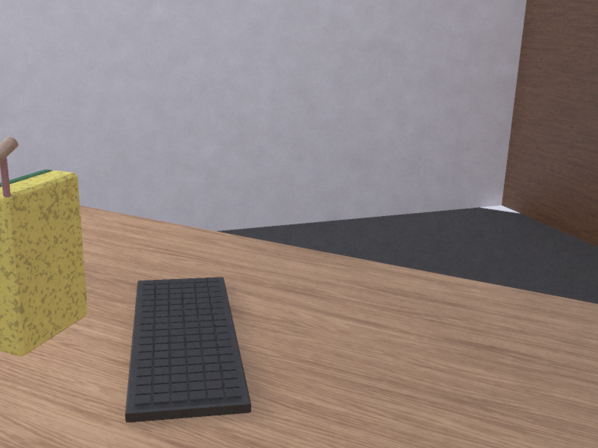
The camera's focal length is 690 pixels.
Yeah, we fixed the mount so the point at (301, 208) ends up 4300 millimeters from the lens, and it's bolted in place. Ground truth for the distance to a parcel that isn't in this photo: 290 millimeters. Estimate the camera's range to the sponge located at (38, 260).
The camera is 401 millimeters from the sponge located at (38, 260).
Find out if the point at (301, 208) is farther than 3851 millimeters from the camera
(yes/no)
yes
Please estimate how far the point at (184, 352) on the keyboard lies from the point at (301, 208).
Straight line: 3482 millimeters.
